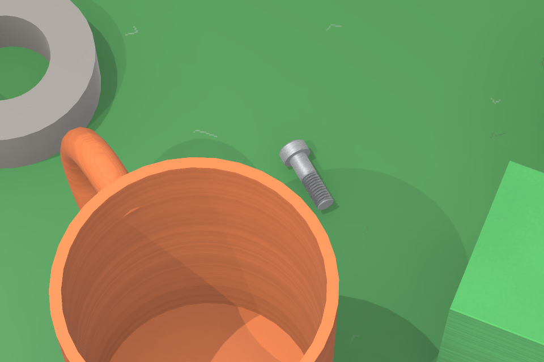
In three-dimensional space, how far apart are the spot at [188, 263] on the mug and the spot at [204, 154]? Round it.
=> approximately 6 centimeters
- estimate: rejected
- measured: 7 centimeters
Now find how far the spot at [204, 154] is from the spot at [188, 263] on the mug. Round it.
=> 7 centimeters
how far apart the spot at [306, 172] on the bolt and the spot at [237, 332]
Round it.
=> approximately 6 centimeters
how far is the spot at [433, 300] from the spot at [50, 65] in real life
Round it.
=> approximately 15 centimeters
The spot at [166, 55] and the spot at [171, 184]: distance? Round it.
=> approximately 14 centimeters
